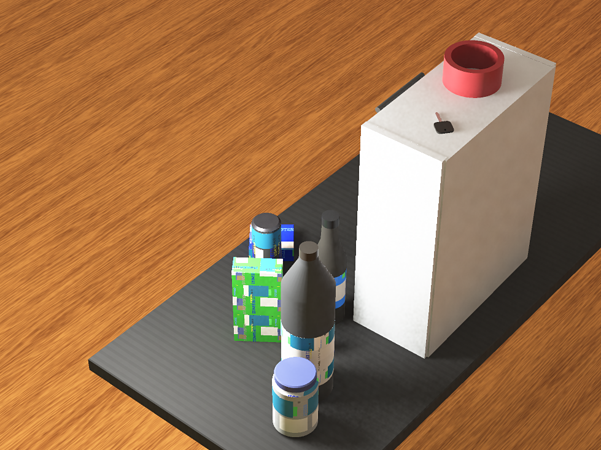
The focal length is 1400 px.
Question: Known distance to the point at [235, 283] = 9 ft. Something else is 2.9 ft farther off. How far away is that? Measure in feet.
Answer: 11.9 ft

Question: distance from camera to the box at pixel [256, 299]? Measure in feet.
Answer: 9.1 ft

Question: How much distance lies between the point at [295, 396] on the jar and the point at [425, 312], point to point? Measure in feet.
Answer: 1.1 ft

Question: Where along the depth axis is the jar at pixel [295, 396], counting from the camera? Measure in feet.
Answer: 8.4 ft

